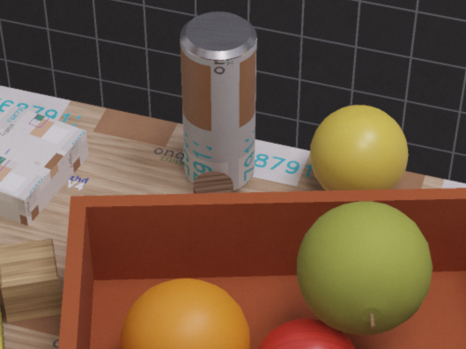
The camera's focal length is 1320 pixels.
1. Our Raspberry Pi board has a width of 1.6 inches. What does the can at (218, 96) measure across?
2 inches
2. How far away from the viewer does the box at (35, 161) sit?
38.1 inches
